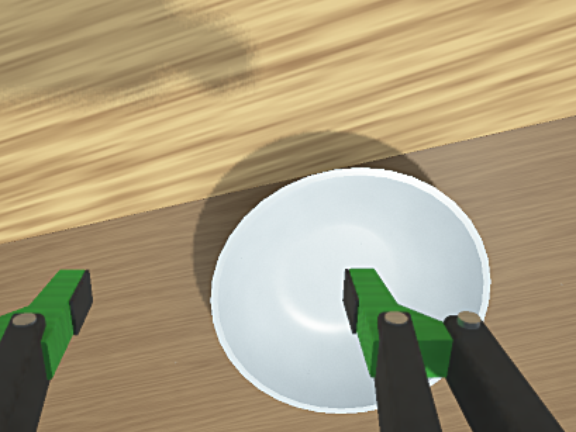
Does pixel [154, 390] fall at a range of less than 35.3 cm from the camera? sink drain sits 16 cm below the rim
yes
